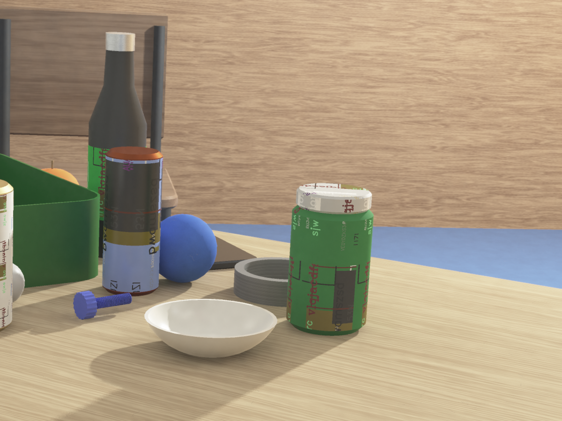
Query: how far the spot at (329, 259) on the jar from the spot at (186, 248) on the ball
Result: about 0.183 meters
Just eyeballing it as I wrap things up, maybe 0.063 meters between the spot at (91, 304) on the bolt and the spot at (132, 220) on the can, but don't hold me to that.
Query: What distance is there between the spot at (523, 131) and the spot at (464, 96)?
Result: about 0.281 meters
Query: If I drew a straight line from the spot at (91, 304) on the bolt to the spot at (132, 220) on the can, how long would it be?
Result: about 0.102 meters
